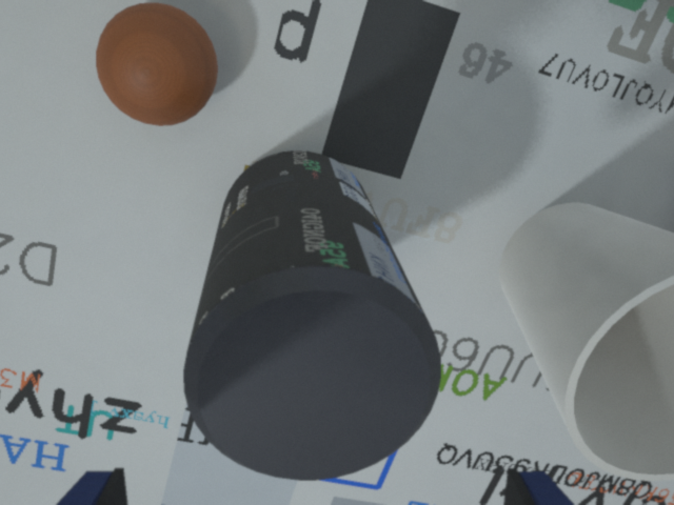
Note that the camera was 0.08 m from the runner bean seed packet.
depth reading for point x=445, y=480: 0.324 m
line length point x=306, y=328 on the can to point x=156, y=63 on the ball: 0.106 m
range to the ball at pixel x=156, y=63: 0.179 m
